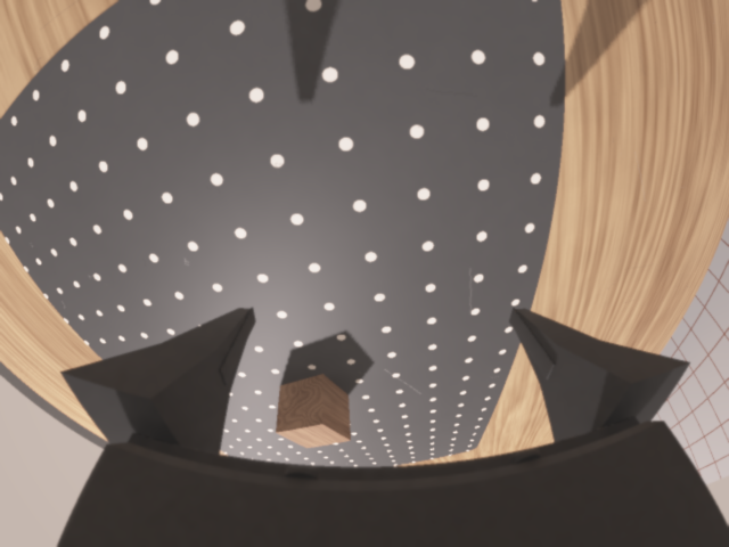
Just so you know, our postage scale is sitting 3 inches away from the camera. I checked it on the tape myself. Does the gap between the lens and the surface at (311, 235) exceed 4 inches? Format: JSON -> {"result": true}
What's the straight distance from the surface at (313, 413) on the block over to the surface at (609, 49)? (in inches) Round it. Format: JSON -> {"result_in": 10}
